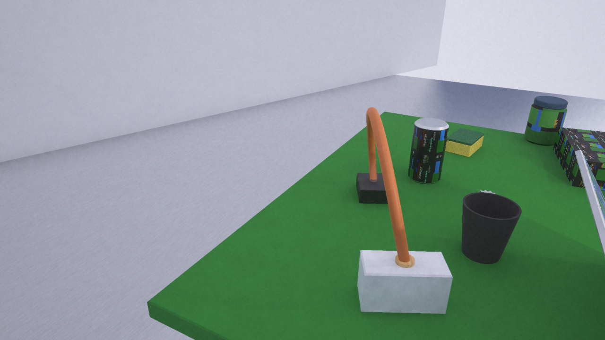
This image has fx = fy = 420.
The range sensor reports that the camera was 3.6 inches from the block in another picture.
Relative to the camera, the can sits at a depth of 32.4 inches.
